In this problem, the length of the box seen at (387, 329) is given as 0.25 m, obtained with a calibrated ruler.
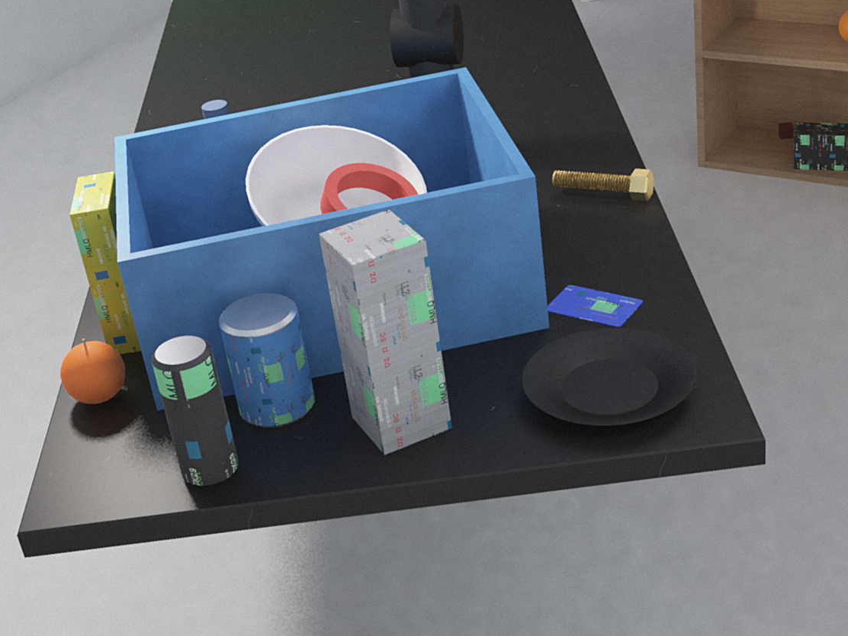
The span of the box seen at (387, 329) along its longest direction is 0.25 m.
